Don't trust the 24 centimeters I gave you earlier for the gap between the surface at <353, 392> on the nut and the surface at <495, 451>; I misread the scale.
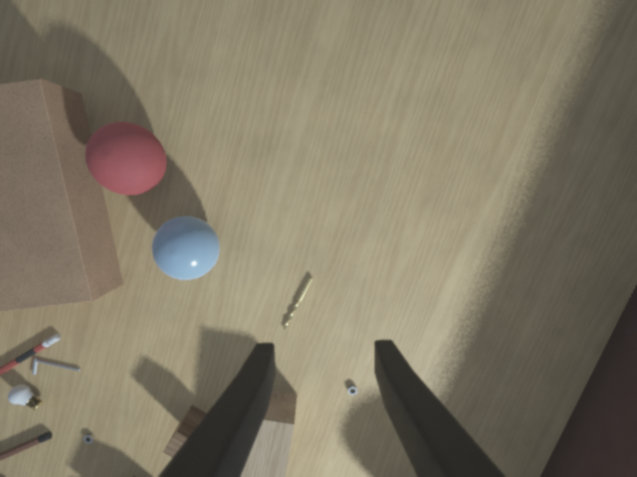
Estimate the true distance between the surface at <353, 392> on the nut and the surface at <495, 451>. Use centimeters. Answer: 18.7 centimeters
